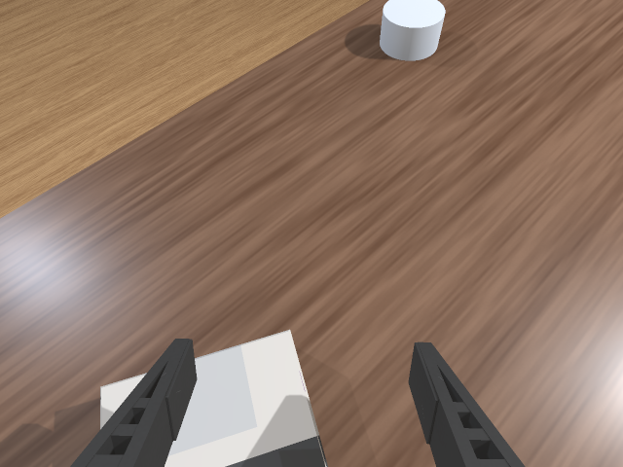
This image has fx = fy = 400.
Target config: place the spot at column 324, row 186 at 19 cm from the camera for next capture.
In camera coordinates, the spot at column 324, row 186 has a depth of 21.3 cm.
